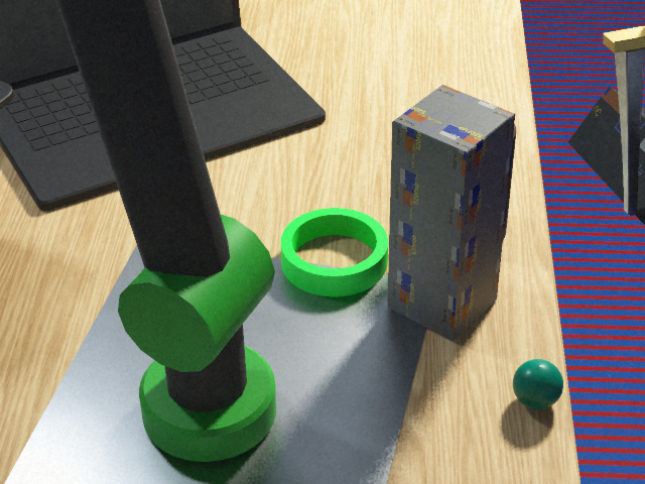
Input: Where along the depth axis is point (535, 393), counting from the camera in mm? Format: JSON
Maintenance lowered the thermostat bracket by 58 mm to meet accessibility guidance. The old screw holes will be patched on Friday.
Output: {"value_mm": 988}
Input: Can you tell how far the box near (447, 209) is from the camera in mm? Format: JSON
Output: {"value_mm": 993}
